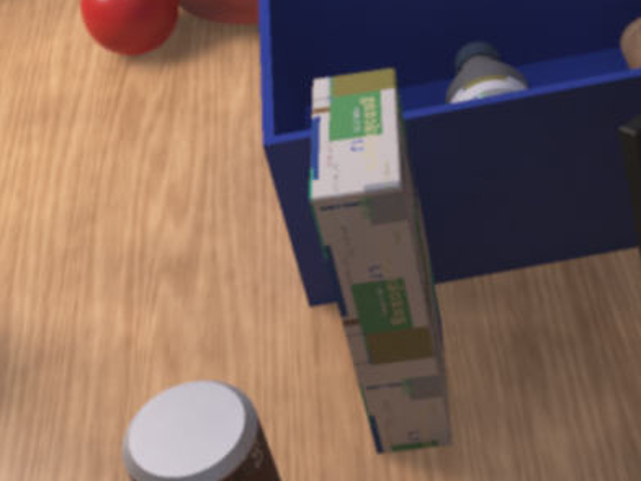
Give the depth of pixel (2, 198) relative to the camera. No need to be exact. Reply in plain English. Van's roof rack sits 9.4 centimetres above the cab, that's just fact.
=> It's roughly 81 centimetres from the lens.
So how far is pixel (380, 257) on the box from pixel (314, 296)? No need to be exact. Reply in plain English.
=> It comes to 18 centimetres.
